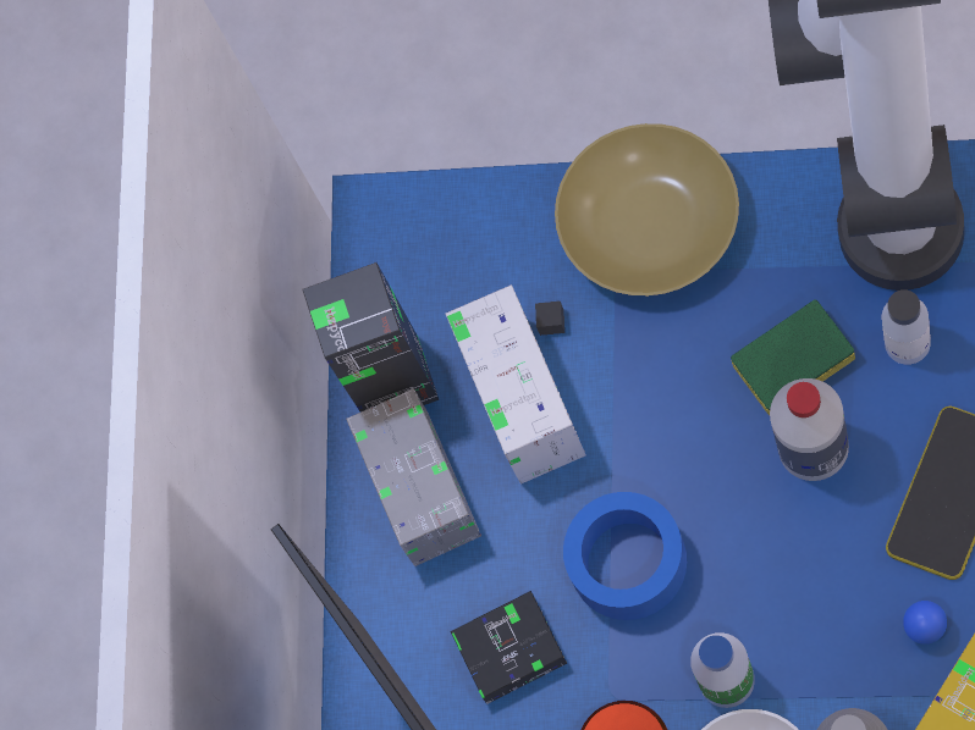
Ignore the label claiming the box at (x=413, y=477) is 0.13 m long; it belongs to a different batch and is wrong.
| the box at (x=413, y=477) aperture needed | 0.07 m |
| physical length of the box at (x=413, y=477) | 0.15 m |
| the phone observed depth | 2.87 m |
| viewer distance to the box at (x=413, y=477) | 2.85 m |
